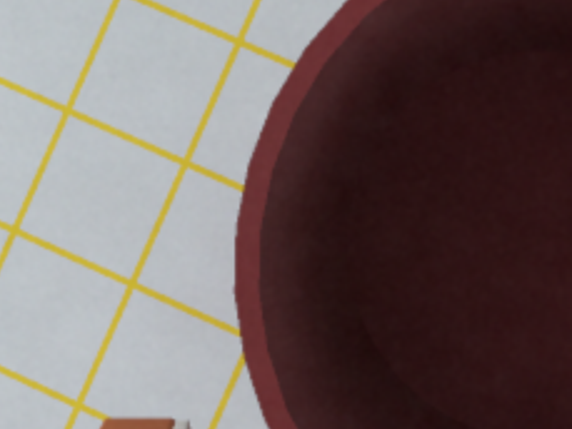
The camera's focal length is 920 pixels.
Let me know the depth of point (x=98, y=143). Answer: 21.4 cm
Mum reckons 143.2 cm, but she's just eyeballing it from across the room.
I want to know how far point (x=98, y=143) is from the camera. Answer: 21.4 cm
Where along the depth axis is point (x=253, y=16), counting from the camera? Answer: 20.7 cm
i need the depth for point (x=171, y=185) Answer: 21.1 cm
